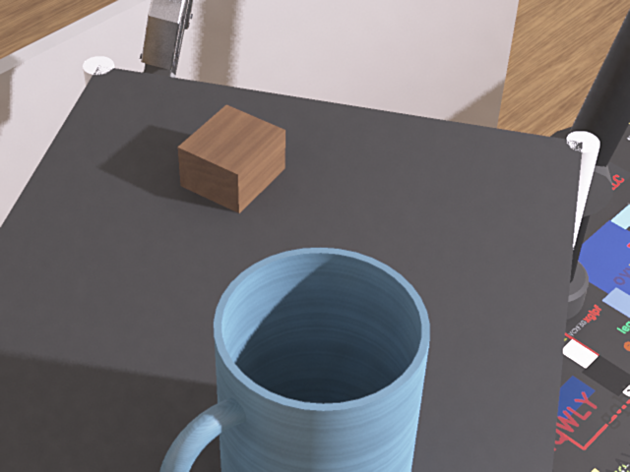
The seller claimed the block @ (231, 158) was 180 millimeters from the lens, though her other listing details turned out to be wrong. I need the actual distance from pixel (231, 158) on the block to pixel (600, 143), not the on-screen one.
Approx. 483 millimeters.
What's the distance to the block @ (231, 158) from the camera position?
Approx. 613 millimeters.
